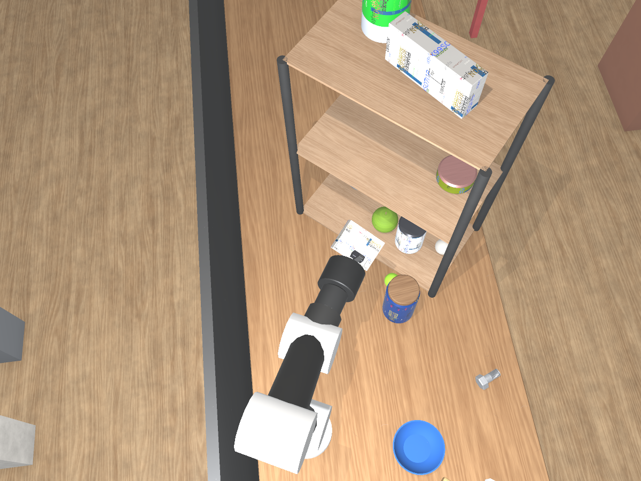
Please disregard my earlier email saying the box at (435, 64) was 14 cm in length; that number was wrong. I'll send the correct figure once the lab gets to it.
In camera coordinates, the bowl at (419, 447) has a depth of 136 cm.
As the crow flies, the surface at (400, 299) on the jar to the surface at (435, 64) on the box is 57.3 cm.
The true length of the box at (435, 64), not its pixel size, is 19.5 cm.
